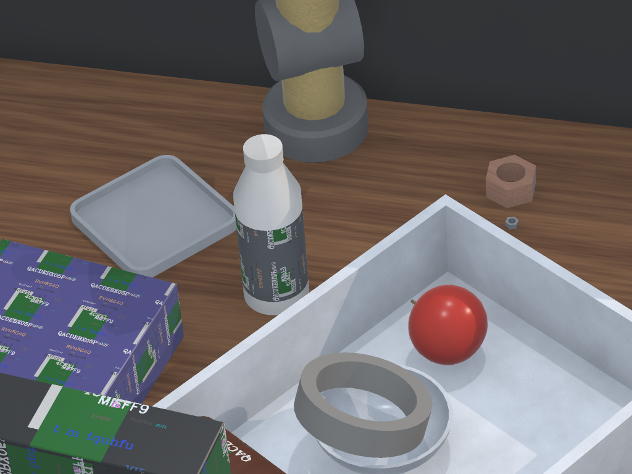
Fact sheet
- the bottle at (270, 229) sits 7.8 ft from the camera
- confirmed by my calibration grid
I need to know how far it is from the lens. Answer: That's 7.8 ft.
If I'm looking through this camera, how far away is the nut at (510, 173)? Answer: The camera is 8.4 ft from the nut at (510, 173).
